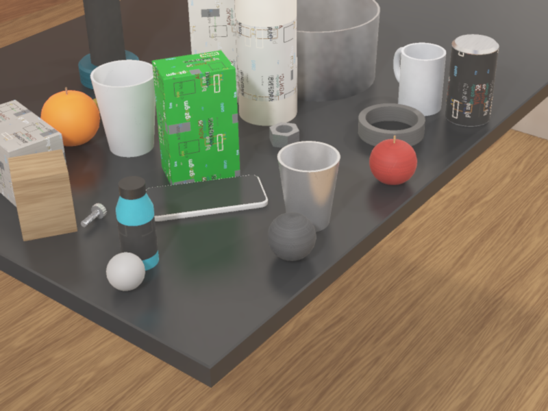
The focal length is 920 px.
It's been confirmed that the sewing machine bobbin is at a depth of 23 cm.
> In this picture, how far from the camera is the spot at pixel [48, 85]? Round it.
about 149 cm
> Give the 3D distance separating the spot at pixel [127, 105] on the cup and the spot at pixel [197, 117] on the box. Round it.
about 12 cm
